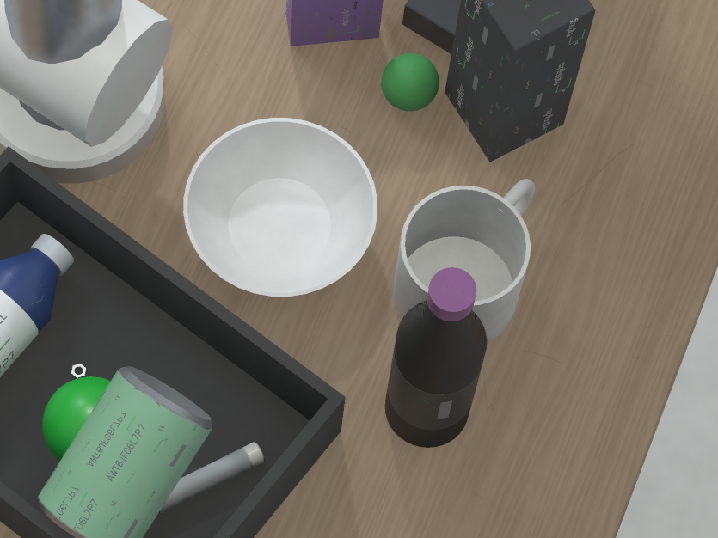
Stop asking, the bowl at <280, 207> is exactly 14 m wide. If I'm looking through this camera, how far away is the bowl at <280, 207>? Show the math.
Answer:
14 m can't be right, so I'll go by the picture.
True span ≈ 13.8 cm
Opposite edges: (183, 207), (377, 207)
Apparent span = 377 - 183 = 194 px
Focal length ≈ 2640 px
Depth = focal length * true span / apparent span = 2640 * 13.8 / 194 = 187.8 cm
